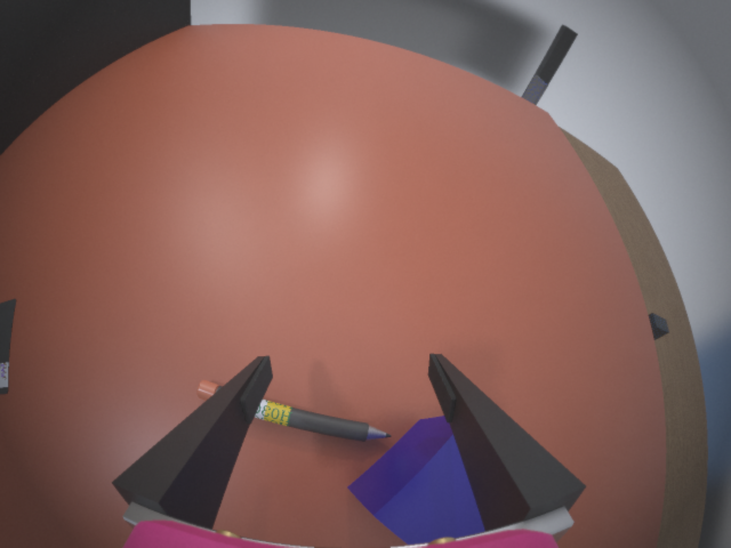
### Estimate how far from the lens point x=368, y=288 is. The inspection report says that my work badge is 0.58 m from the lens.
0.205 m, roughly.

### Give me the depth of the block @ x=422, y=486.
Around 0.091 m.

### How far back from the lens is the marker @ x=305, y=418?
That's 0.141 m.

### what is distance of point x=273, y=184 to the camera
Looks like 0.237 m.

